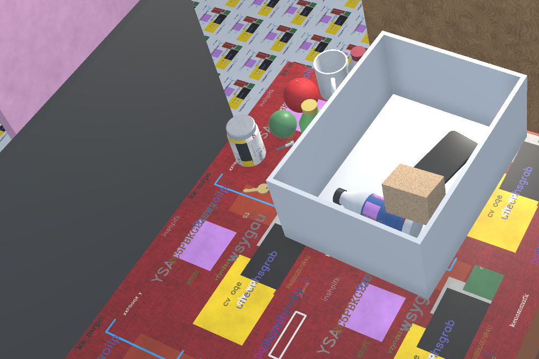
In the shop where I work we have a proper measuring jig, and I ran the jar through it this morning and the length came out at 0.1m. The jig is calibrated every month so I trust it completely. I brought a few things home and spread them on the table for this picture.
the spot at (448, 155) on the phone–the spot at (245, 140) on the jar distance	0.4m
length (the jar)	0.1m
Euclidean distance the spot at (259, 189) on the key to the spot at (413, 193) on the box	0.3m
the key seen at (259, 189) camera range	1.7m
